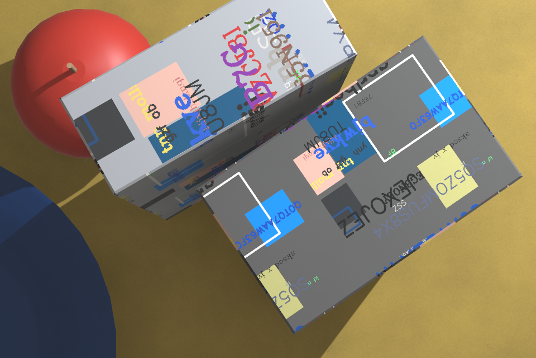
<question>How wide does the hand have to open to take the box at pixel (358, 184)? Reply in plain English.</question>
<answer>Looks like 6 centimeters.</answer>
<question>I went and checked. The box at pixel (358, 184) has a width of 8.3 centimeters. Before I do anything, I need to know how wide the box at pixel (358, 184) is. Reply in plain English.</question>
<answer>8.3 centimeters</answer>
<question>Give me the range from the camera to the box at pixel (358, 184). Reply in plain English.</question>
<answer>The depth is 45.1 centimeters.</answer>
